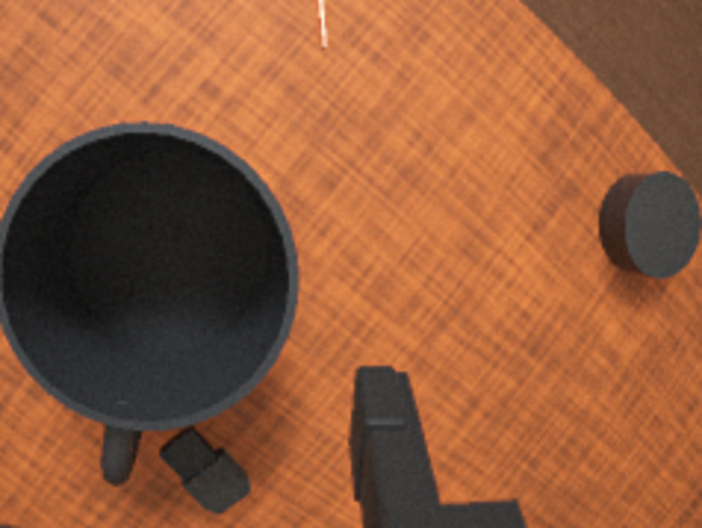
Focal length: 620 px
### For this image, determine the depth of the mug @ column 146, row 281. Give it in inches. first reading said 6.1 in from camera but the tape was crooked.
Roughly 9.9 in.

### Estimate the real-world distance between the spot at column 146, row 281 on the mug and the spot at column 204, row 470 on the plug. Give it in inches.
My estimate is 3.4 in.

